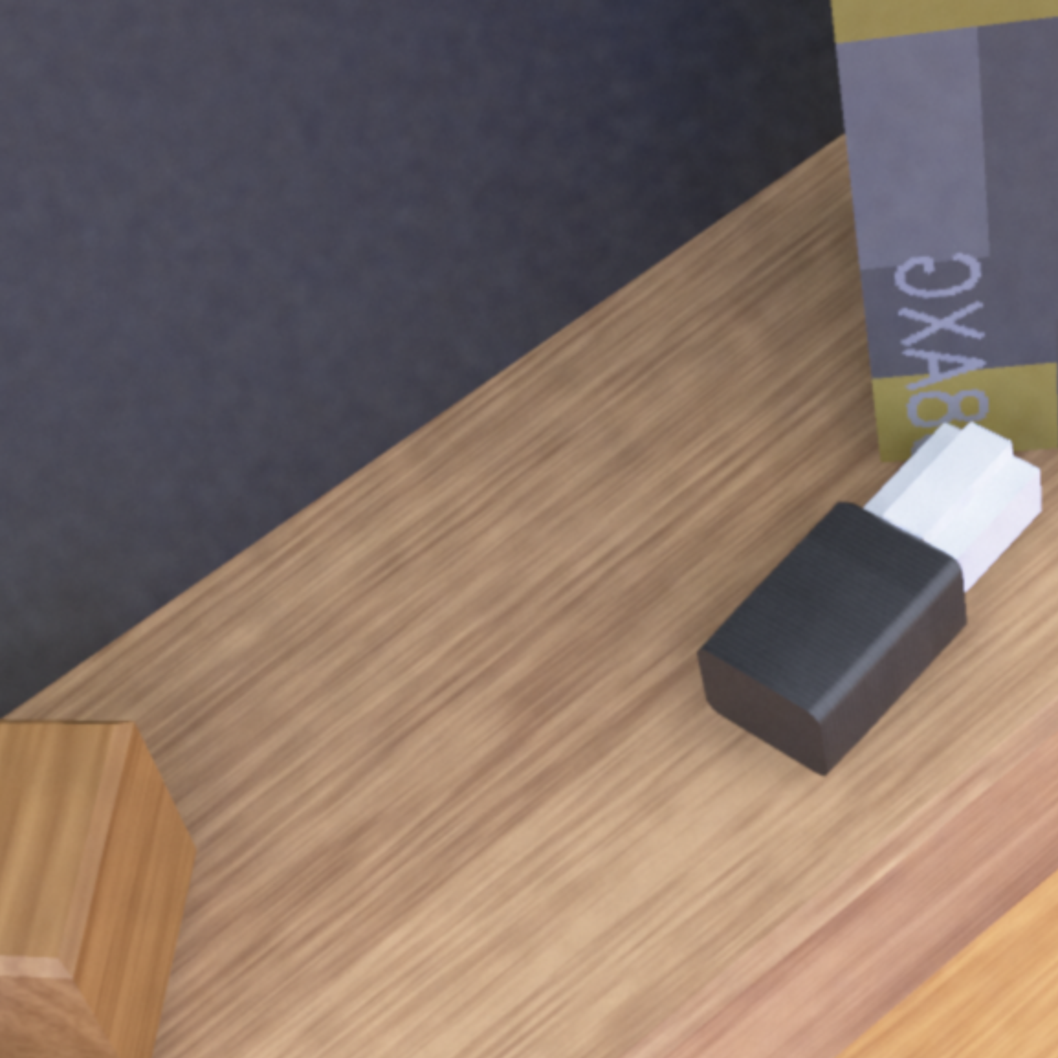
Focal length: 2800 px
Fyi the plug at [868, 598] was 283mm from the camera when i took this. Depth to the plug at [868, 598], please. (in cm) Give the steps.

Distance from the camera = 28.3 cm (given)
No estimate is needed, so the answer is 28.3 cm.
